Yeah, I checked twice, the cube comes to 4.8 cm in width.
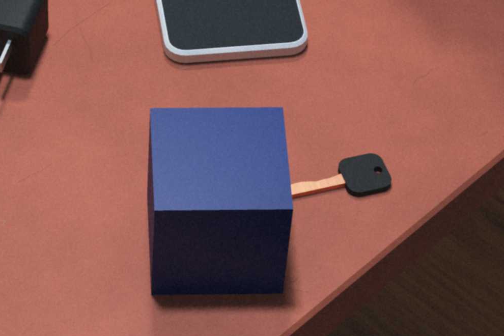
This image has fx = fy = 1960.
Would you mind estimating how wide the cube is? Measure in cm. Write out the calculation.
True span ≈ 4.8 cm (from the question)
So the width is 4.8 cm.
